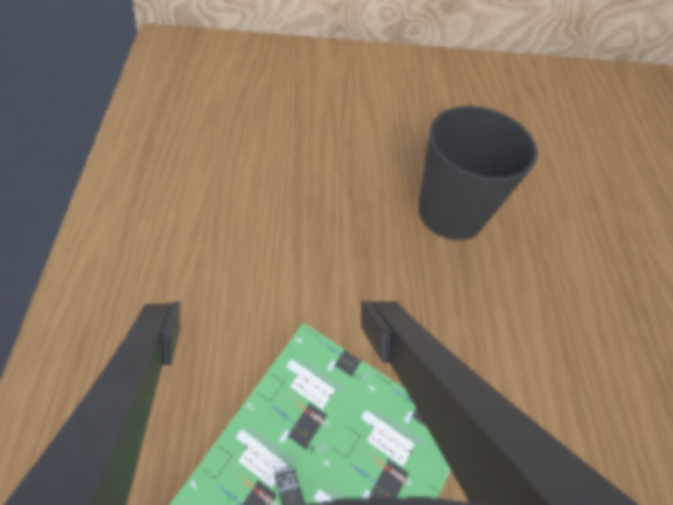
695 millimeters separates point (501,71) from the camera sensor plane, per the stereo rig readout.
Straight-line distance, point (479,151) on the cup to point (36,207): 1344 millimeters.
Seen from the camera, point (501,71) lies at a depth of 695 millimeters.
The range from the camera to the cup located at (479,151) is 540 millimeters.
